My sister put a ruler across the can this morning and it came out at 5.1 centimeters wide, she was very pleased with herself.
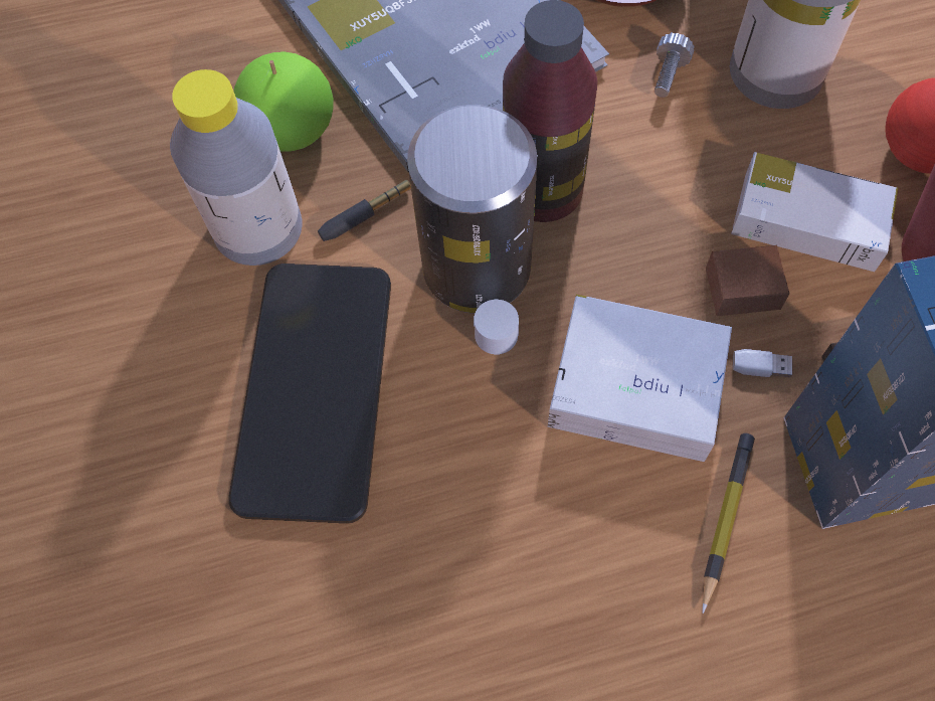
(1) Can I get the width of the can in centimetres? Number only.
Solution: 5.1
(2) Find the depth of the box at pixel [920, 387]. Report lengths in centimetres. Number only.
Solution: 34.3
